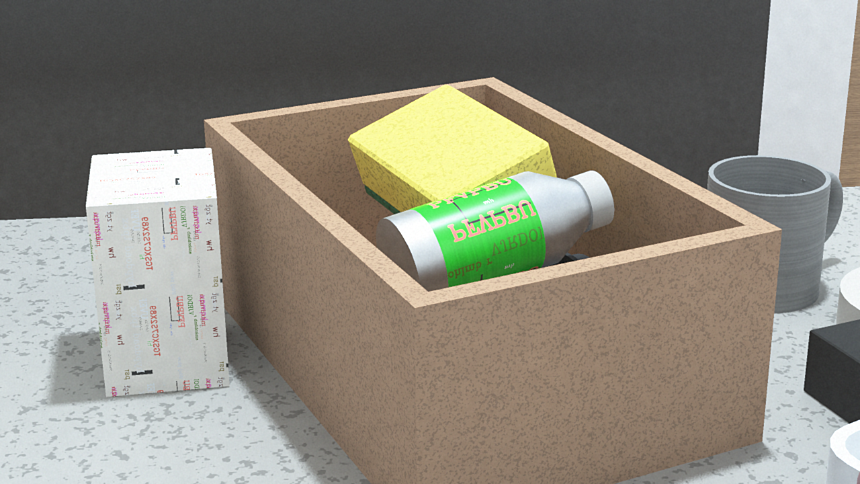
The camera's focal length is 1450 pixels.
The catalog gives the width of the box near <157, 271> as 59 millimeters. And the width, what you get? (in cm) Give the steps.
Actual size: about 5.9 cm, as given
There's nothing to calculate: the width is 5.9 cm.
